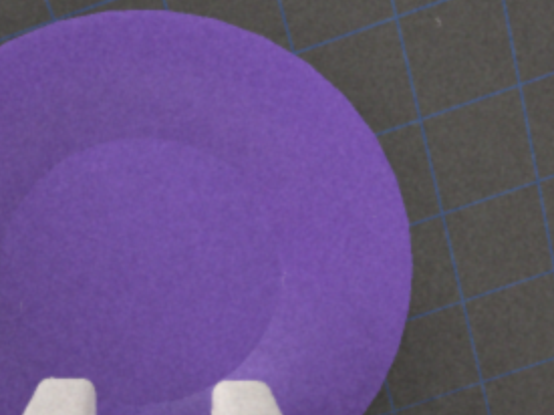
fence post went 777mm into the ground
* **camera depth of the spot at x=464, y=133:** 196mm
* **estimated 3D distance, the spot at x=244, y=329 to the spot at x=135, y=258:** 38mm
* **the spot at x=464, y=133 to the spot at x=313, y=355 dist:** 74mm
